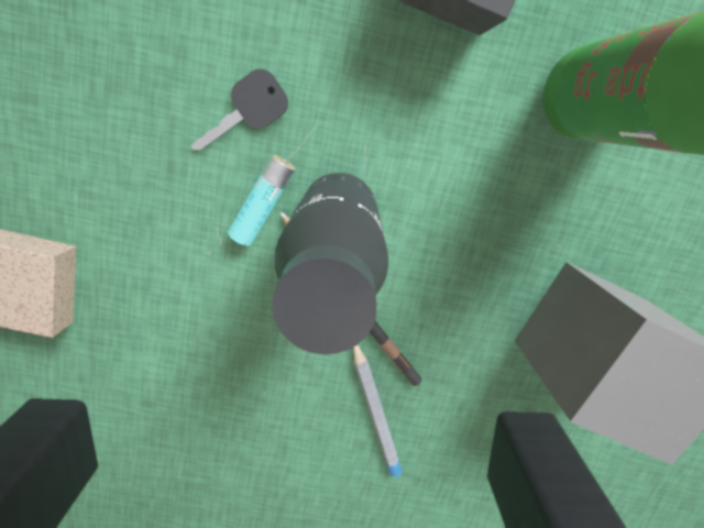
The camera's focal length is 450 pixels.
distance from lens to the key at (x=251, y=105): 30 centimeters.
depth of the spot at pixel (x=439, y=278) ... 34.4 centimeters
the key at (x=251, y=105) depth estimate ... 30 centimeters
